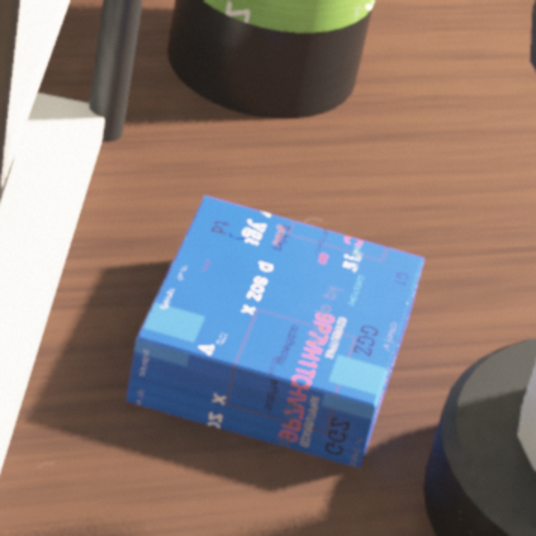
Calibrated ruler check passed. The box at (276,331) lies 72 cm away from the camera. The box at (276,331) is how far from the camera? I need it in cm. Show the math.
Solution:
Distance: about 72.0 cm (from the question)
No estimate is needed, so the answer is 72.0 cm.
